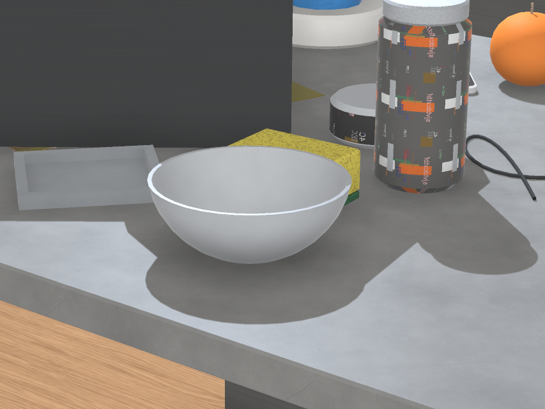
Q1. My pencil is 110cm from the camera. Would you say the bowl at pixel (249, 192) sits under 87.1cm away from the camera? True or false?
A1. False.

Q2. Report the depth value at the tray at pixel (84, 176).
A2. 127.1cm.

